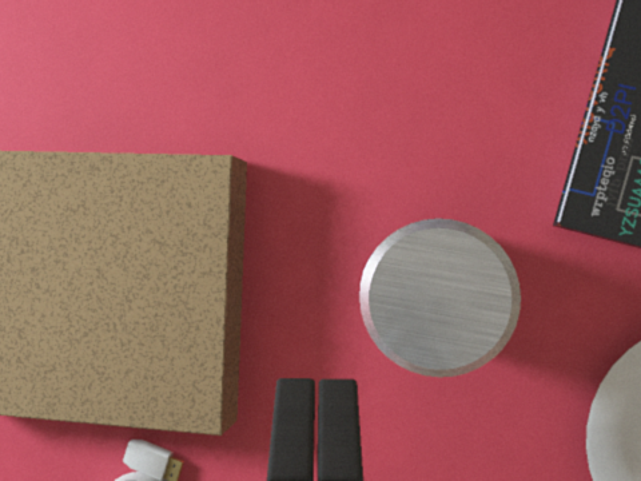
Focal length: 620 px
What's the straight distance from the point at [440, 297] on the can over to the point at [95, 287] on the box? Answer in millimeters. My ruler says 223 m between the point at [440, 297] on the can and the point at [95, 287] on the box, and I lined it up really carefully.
About 223 mm, going by the photo. Is 223 m a typo?
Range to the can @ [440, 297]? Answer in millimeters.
Approx. 252 mm
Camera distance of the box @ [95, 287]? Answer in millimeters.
Approx. 376 mm
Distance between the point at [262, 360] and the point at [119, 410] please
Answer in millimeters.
Approx. 90 mm
